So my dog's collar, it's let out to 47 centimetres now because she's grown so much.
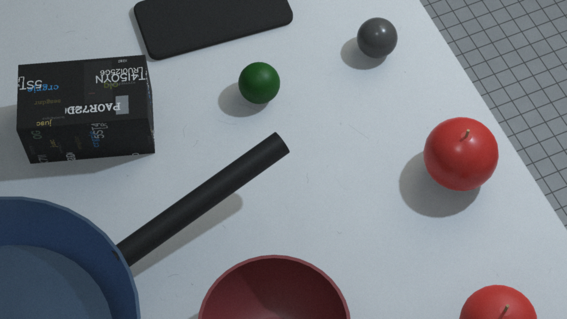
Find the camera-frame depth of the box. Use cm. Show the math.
Real size ≈ 12.0 cm
Opposite edges: (17, 114), (152, 104)
Apparent size = √((152 - 17)² + (114 - 104)²) = 135 px
Focal length ≈ 1020 px
Depth = focal length · real size / apparent size = 1020 · 12.0 / 135 = 90.7 cm
